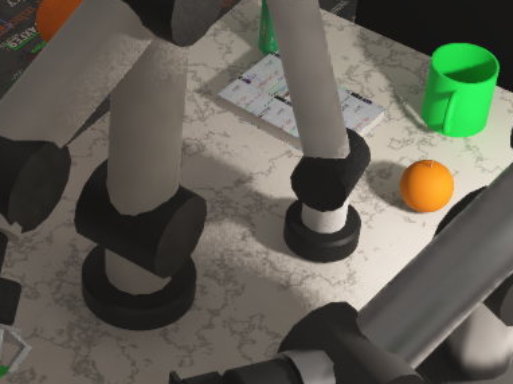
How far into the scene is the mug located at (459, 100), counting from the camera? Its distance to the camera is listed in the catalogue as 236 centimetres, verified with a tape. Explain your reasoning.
Depth ≈ 236.0 cm (from the question)
So the depth is 236.0 cm.
